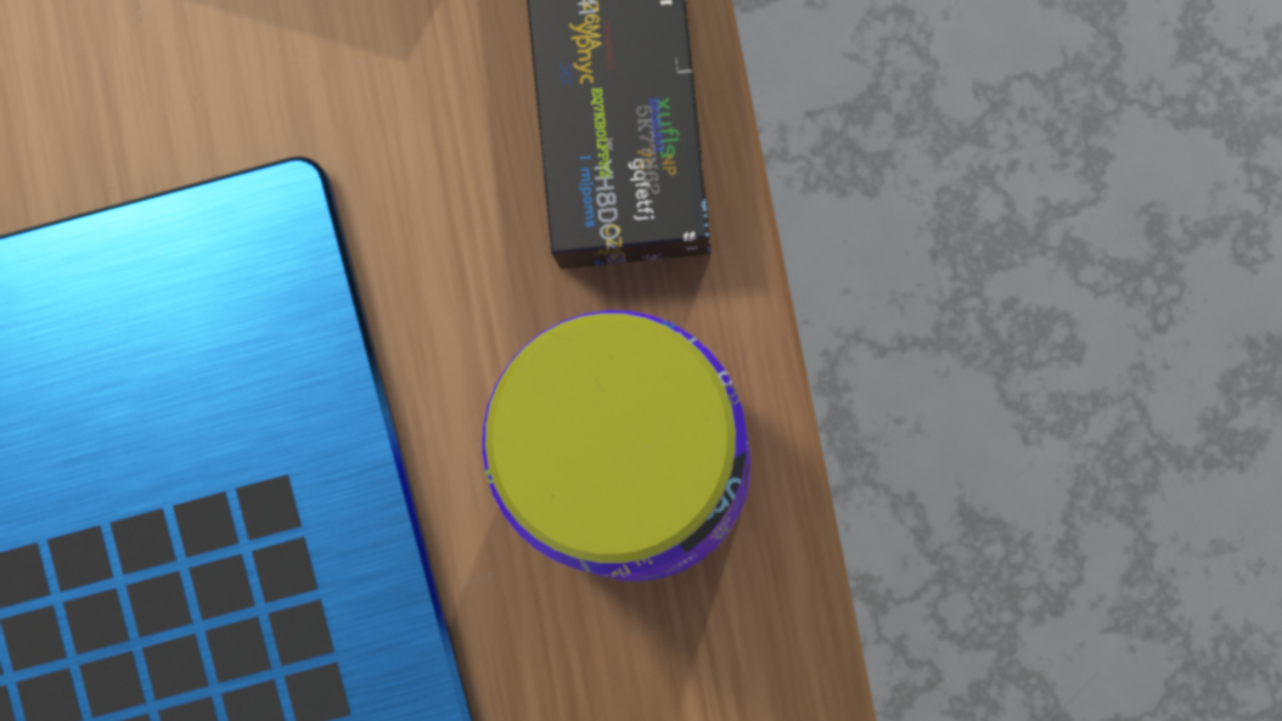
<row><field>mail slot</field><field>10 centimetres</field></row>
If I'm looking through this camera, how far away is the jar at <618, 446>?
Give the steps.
Physical size ≈ 6.8 cm
Opposite edges: (484, 467), (745, 427)
Size in the image = √((745 − 484)² + (467 − 427)²) = 264 px
Focal length ≈ 2810 px
Distance from the camera = focal length × physical size ÷ size in the image = 2810 × 6.8 ÷ 264 = 72.4 cm
